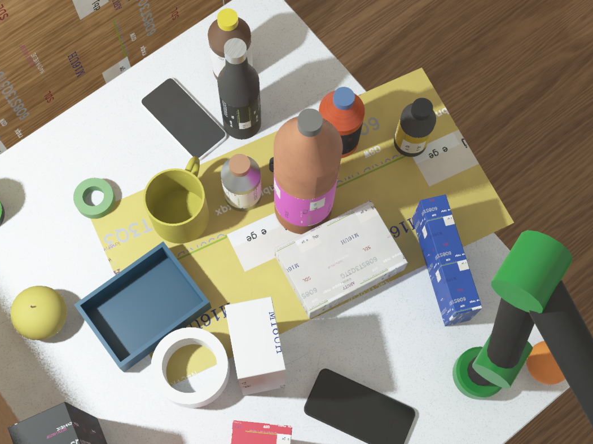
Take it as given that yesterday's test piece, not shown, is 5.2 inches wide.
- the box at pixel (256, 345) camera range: 42.6 inches
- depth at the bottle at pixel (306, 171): 42.3 inches
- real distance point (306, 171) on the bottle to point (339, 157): 1.9 inches
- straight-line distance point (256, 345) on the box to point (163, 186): 12.8 inches
